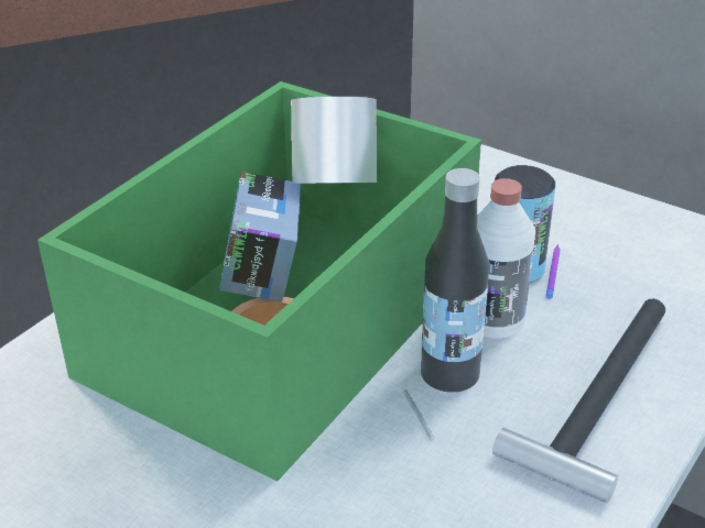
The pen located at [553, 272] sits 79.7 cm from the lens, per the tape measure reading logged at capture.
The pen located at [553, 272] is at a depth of 79.7 cm.
